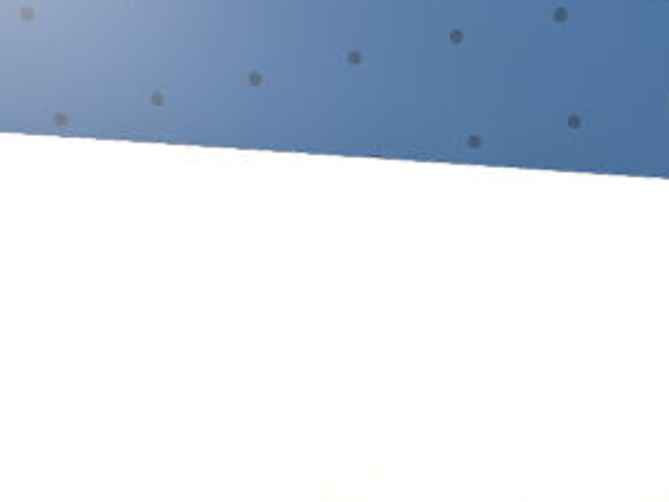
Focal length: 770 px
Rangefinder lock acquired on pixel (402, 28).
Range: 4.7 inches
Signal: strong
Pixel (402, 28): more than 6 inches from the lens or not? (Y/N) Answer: N
